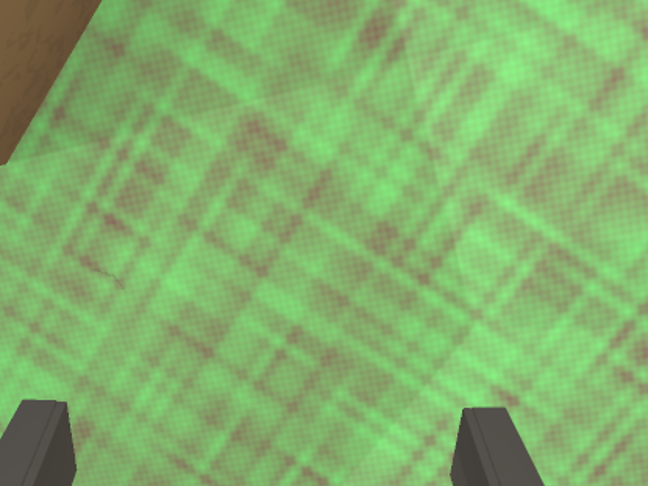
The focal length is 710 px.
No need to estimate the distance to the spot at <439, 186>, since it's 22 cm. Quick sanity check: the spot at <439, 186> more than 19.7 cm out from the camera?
yes
